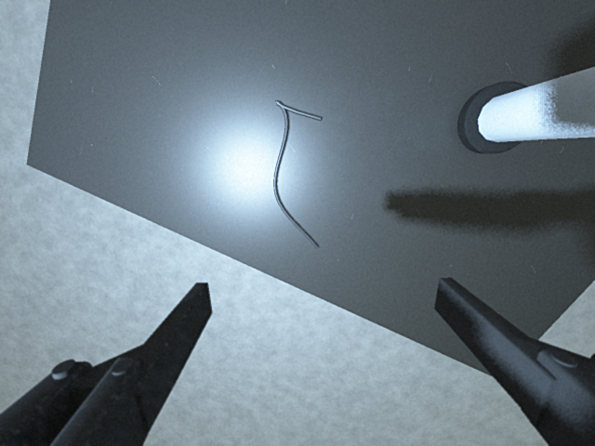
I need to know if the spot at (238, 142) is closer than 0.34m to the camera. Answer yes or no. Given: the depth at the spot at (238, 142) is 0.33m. yes
